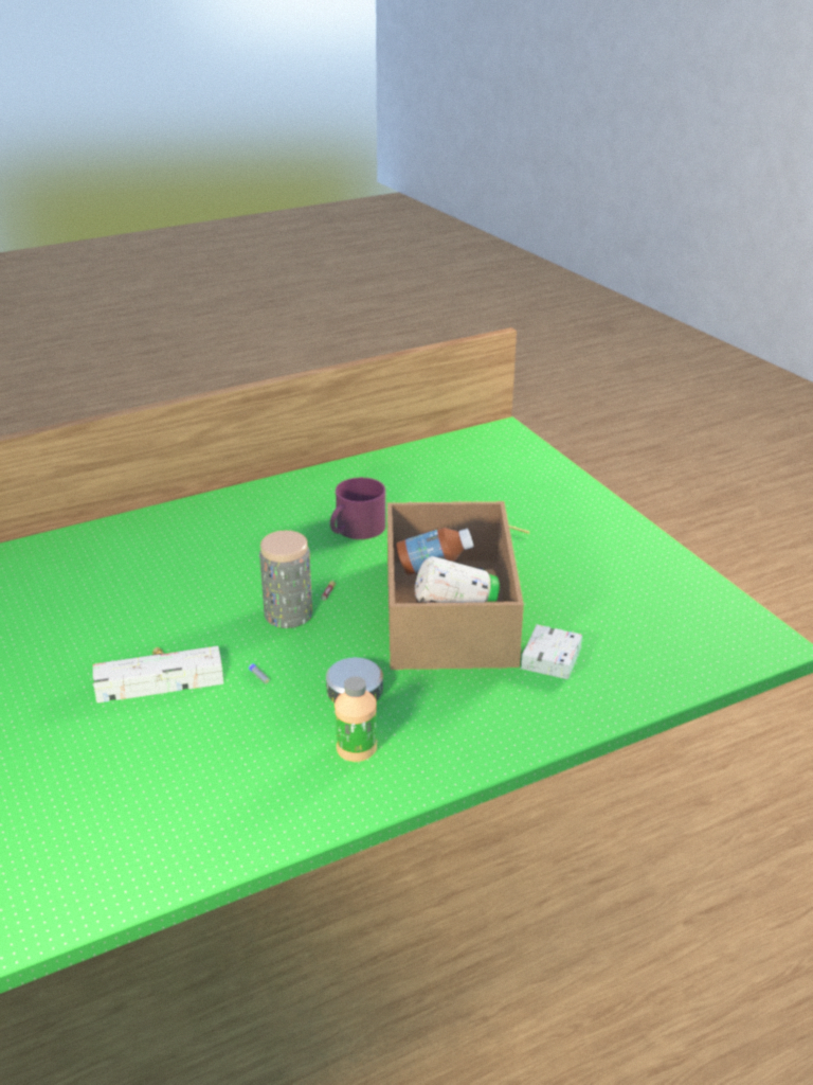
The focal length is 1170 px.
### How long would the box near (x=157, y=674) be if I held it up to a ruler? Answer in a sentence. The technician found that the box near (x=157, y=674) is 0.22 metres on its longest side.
It's 0.22 metres long.

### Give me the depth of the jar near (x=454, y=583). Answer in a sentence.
That's 2.14 metres.

